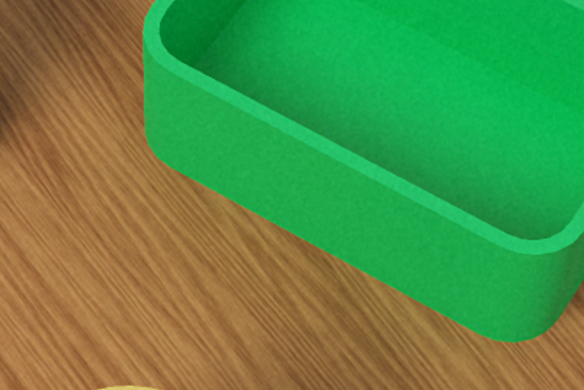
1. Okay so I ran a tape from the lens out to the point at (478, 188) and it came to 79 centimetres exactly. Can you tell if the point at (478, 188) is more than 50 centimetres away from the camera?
Yes
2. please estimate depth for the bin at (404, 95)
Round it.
81 centimetres
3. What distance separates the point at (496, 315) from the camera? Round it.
75 centimetres
